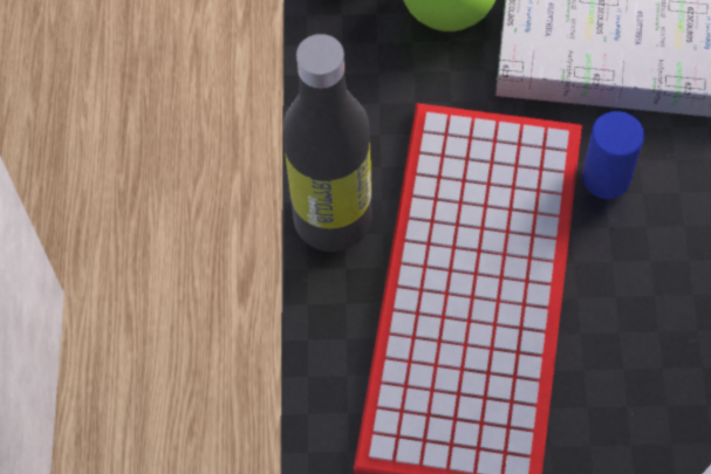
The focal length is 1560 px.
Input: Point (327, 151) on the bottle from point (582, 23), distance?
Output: Roughly 29 cm
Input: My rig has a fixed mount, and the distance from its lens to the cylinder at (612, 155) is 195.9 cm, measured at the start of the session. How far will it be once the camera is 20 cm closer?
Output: 175.9 cm
